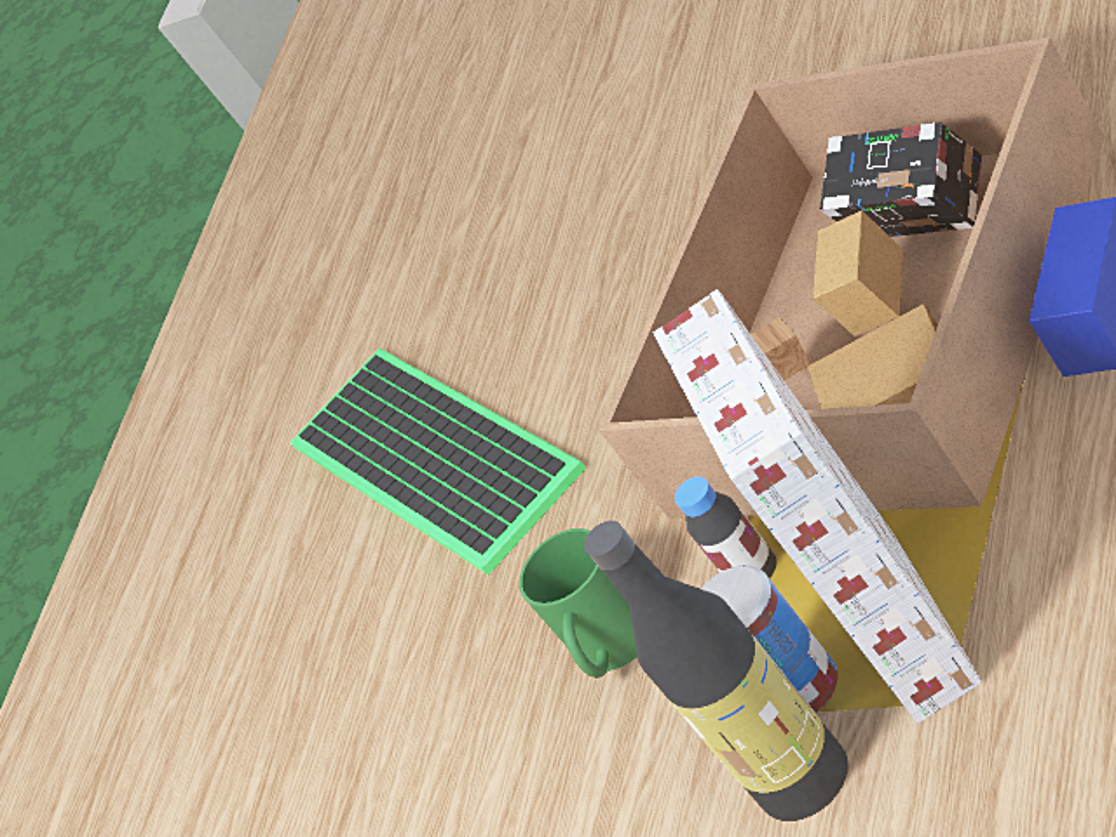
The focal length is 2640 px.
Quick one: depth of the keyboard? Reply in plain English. It's about 2.44 m away.
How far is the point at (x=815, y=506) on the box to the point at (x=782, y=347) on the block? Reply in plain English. My estimate is 0.4 m.
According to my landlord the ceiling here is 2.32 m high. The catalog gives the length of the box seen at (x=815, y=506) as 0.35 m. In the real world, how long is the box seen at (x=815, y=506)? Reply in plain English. 0.35 m end to end.
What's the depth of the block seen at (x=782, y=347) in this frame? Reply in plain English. It's 2.21 m away.
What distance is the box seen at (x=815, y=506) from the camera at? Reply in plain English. 1.82 m.
